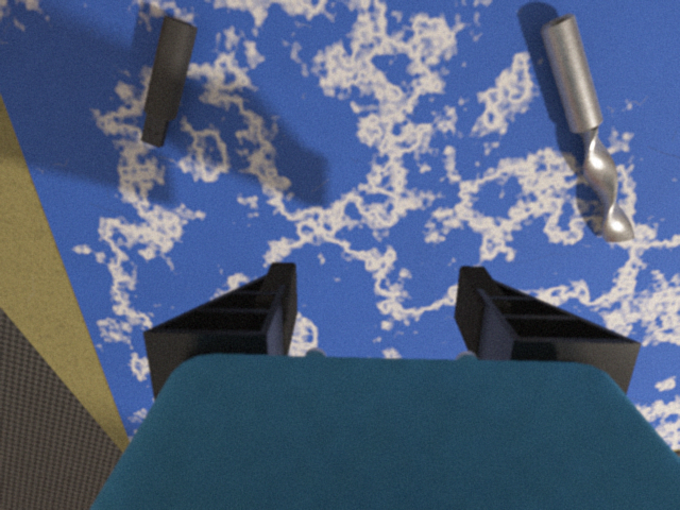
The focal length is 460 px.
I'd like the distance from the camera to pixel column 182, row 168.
About 203 mm from the camera.
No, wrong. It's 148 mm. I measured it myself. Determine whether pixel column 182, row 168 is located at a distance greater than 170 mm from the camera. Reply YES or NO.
NO
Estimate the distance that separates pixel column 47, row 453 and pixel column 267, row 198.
I get 1087 mm.
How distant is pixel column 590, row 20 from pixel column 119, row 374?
It comes to 199 mm.
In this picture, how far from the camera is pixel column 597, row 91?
Depth: 136 mm.
